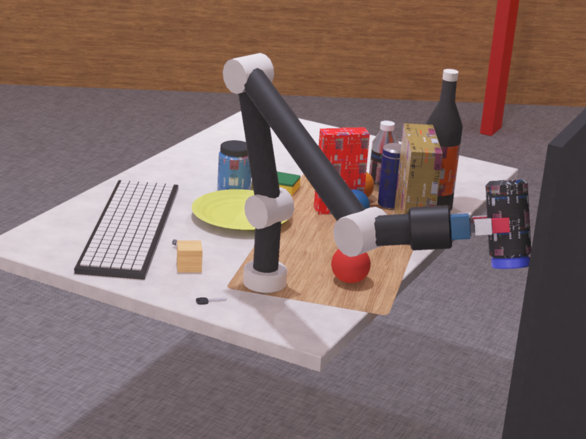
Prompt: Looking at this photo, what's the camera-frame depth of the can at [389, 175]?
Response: Depth: 2.56 metres.

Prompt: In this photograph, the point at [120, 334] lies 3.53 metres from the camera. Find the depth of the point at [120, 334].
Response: Based on your figure, 3.53 metres.

